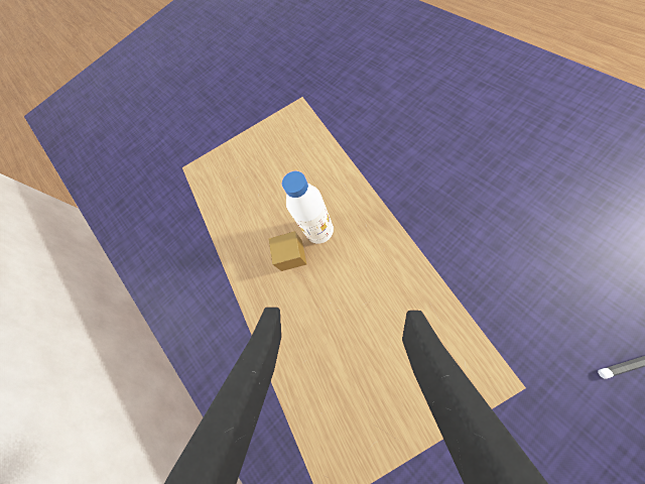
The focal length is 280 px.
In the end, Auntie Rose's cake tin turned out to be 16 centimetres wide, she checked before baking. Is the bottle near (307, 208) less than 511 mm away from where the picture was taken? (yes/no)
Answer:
yes
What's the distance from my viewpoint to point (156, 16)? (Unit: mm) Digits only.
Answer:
806
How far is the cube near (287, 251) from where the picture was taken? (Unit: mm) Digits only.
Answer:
427
